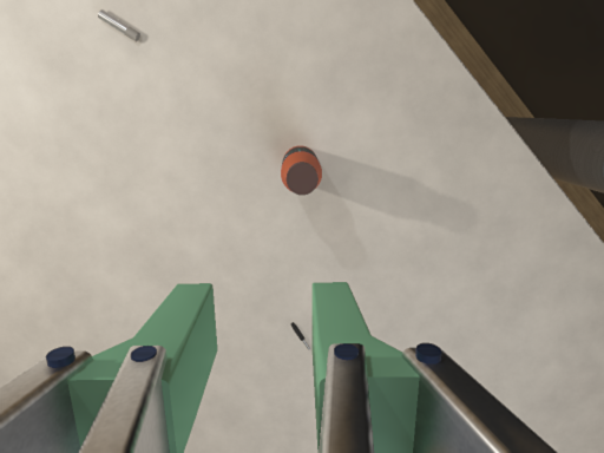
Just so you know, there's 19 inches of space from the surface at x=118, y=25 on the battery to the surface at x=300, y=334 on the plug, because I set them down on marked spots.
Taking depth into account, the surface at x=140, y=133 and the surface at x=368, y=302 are 16 inches apart.
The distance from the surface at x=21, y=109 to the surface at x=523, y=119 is 33 inches.
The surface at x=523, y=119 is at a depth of 32 inches.
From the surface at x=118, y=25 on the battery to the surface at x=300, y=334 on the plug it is 19 inches.
